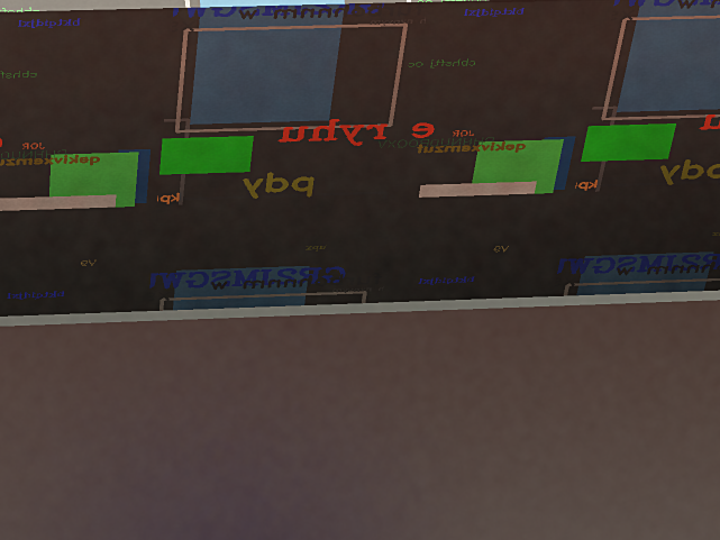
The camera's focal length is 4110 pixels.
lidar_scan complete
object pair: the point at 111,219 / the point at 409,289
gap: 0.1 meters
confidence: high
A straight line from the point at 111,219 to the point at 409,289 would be 0.1 meters long.
